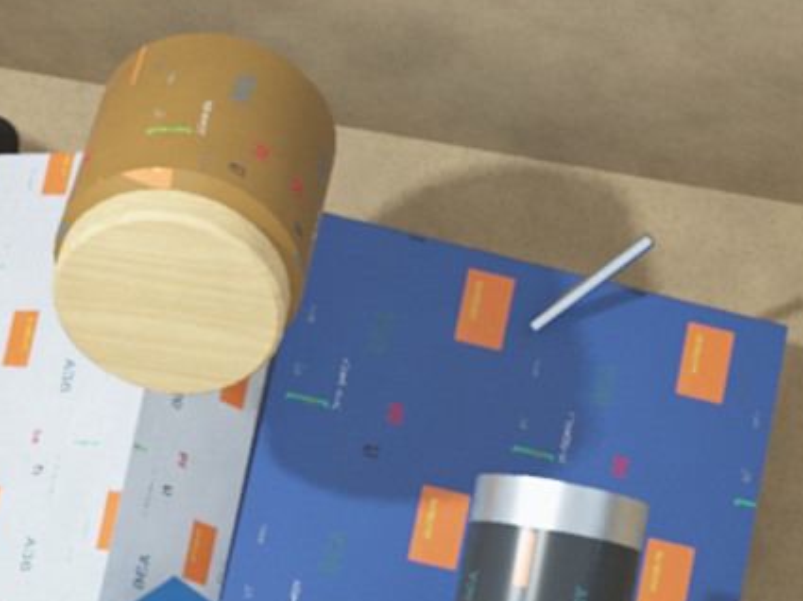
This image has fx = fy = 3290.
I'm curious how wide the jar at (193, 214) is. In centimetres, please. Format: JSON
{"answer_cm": 8}
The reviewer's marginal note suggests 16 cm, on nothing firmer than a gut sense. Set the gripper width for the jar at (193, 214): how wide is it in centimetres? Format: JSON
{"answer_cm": 8}
